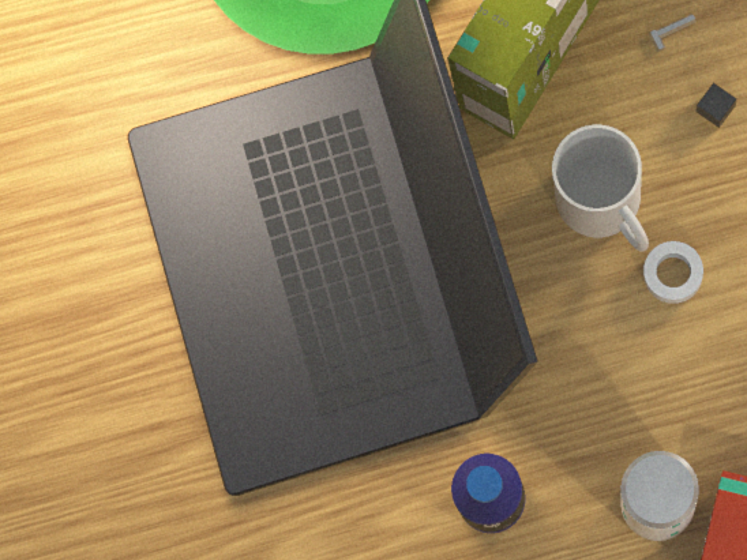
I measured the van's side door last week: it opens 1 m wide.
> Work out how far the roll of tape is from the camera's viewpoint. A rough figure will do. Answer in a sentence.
The camera sees the roll of tape at a depth of 2.3 m.
